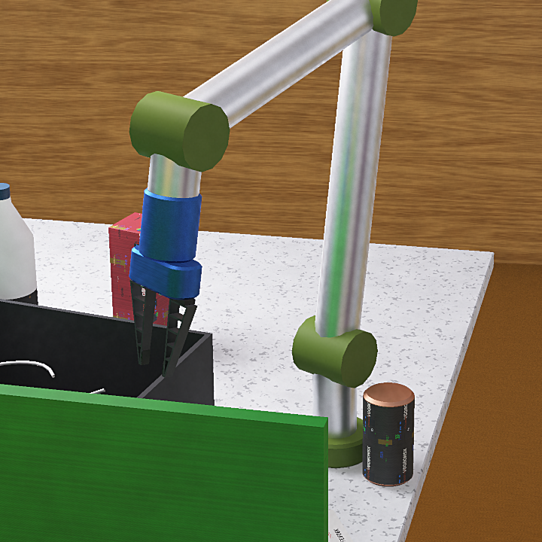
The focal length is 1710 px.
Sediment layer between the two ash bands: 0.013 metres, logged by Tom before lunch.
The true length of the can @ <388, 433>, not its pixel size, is 0.13 metres.
